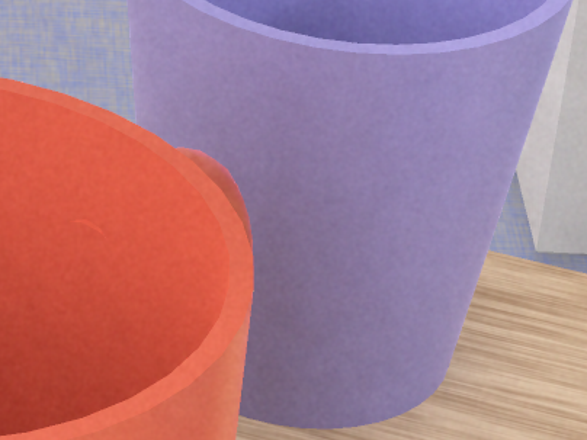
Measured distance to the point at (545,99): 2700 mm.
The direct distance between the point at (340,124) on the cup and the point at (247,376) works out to 69 mm.
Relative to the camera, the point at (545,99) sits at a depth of 2700 mm.
